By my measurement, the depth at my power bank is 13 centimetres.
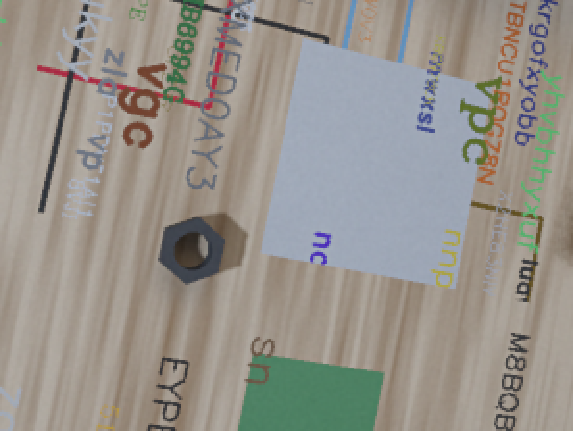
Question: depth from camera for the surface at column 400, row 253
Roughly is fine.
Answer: About 30 centimetres.

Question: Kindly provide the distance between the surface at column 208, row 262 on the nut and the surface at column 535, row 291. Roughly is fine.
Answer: About 13 centimetres.

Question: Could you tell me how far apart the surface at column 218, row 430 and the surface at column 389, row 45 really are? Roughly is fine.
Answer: About 15 centimetres.

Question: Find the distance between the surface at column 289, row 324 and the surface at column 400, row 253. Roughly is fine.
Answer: About 5 centimetres.

